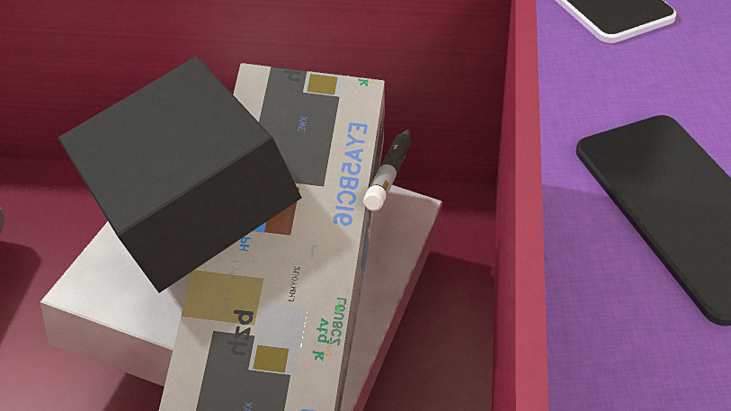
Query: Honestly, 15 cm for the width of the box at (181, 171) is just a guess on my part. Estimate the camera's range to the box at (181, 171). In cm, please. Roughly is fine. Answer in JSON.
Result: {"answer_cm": 36}
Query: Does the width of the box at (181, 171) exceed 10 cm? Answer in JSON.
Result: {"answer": false}
